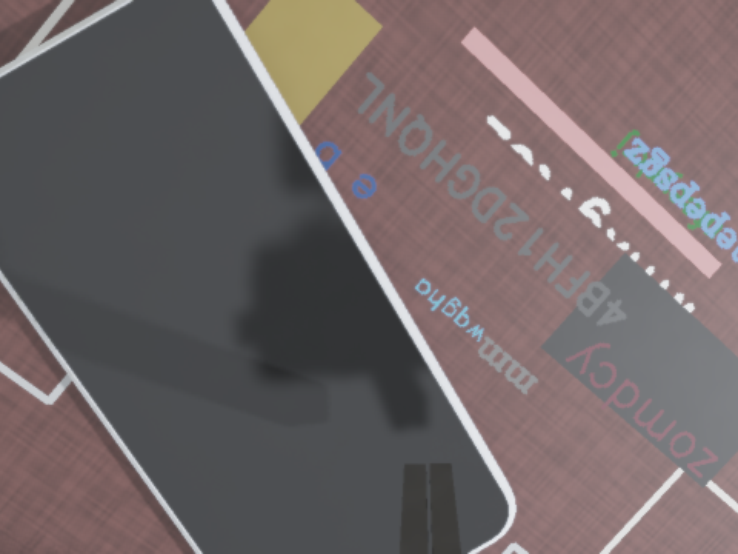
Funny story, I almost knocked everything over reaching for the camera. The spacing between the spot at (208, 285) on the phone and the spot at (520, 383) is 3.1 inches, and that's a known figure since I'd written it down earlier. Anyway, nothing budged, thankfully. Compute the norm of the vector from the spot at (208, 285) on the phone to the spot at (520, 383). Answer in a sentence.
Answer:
I get 3.1 inches.
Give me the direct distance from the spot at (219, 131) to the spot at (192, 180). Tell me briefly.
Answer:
0.5 inches
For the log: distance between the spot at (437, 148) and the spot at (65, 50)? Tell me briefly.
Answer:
3.2 inches
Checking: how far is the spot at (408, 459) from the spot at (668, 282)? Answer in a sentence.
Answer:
It comes to 3 inches.
